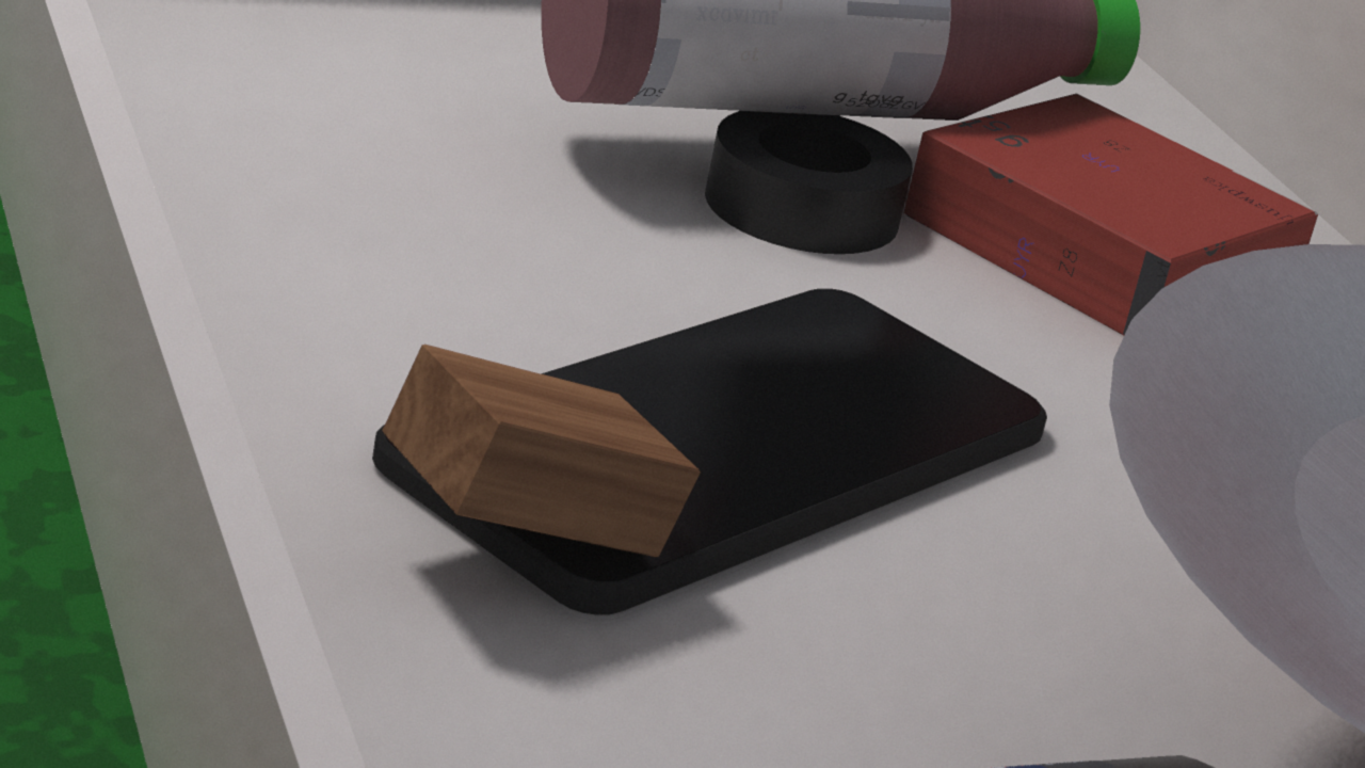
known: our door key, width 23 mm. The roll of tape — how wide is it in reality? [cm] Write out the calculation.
Depth: about 73.8 cm
Endpoints: (711, 162), (904, 199)
Span in pixels = sqrt((904 - 711)^2 + (199 - 162)^2) = 197 px
Focal length: about 2690 px
Actual span = depth * span in pixels / focal length = 73.8 * 197 / 2690 = 5.4 cm
